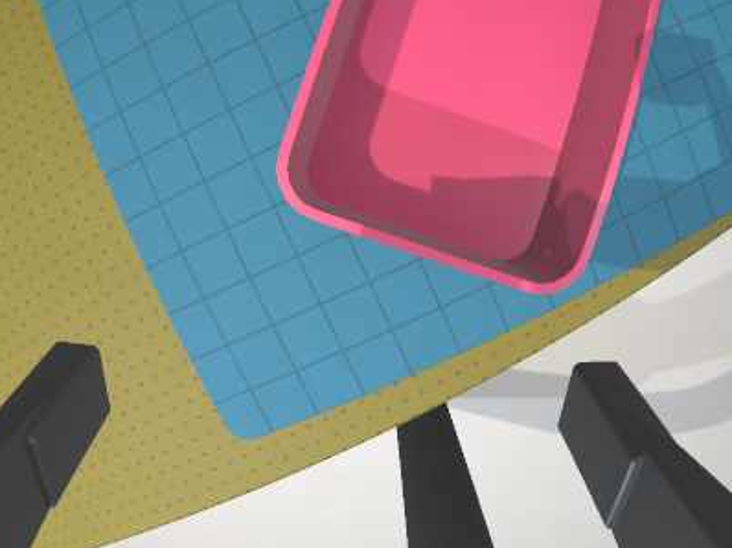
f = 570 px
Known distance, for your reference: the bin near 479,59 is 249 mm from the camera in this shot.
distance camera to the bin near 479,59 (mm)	249
